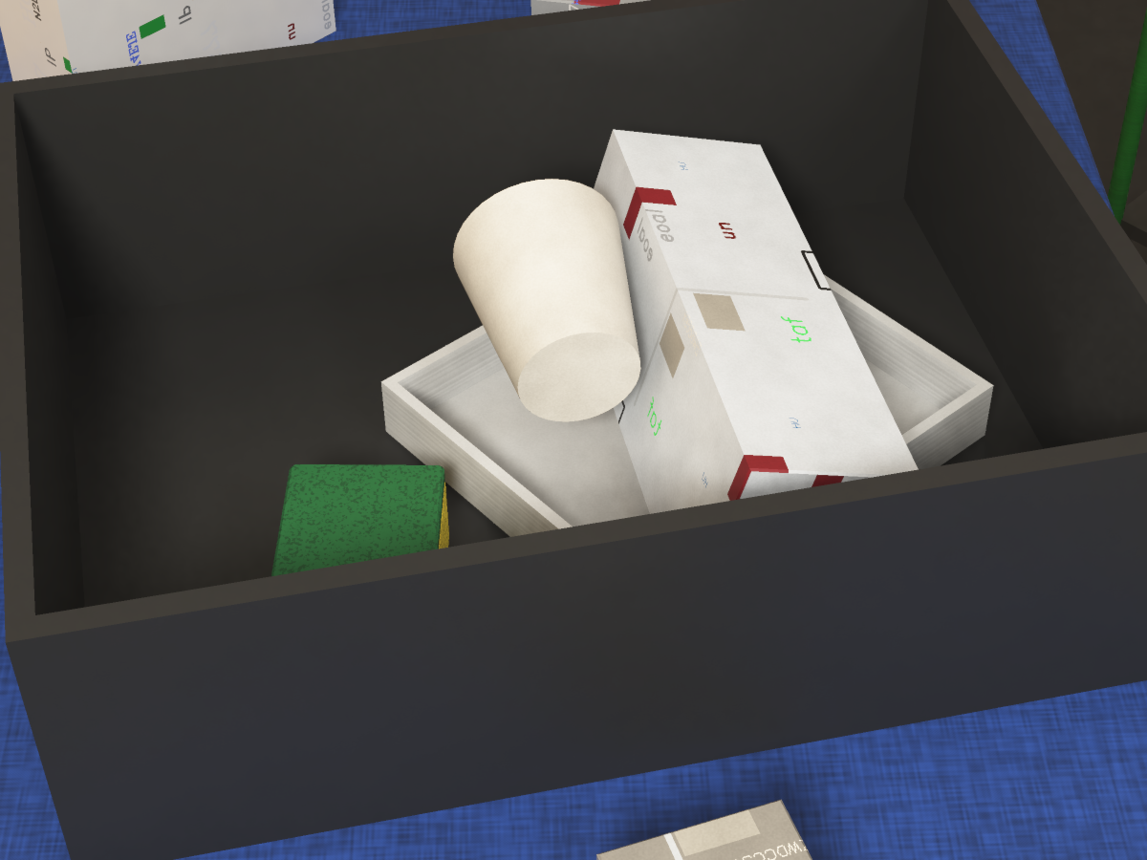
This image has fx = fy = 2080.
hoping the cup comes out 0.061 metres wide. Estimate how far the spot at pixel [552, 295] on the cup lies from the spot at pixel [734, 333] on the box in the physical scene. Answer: about 0.069 metres
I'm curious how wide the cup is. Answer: about 0.059 metres
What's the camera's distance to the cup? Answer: about 0.77 metres
